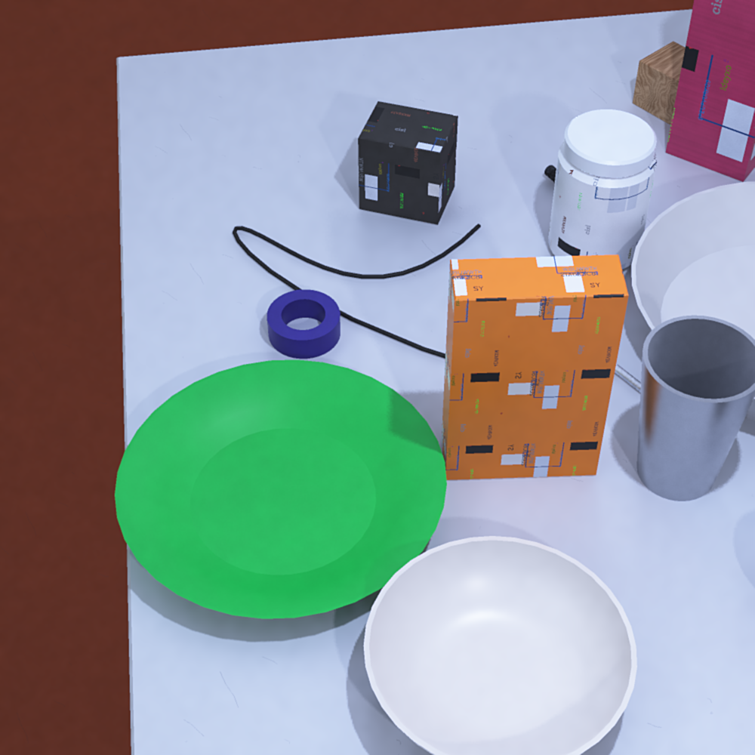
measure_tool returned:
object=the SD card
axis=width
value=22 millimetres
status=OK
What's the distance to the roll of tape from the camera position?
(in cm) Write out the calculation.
Physical span ≈ 5.2 cm
Edges: (267, 323), (340, 323)
Apparent span = 340 - 267 = 73 px
Focal length ≈ 1340 px
Distance = focal length * physical span / apparent span = 1340 * 5.2 / 73 = 95.5 cm
